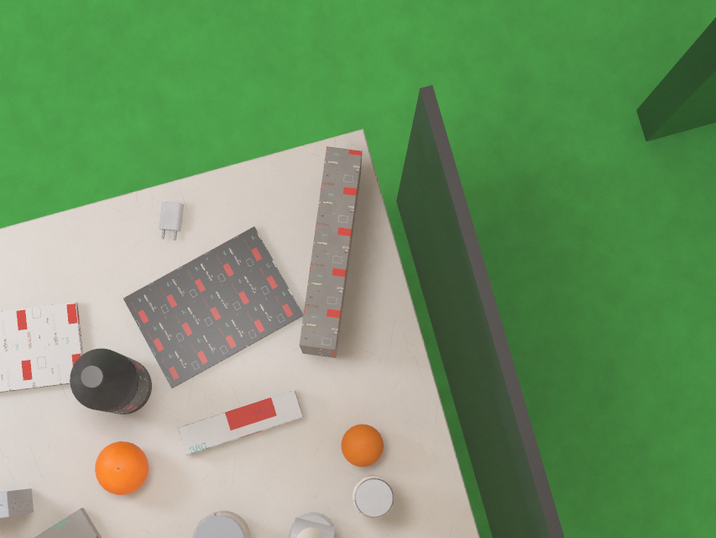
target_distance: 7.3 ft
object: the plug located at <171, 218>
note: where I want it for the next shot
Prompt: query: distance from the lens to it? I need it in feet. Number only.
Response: 8

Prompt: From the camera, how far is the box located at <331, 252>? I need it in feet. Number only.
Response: 7.4

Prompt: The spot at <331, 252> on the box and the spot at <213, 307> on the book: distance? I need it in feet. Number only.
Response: 0.9

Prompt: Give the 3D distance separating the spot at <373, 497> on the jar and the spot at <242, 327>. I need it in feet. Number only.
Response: 1.2

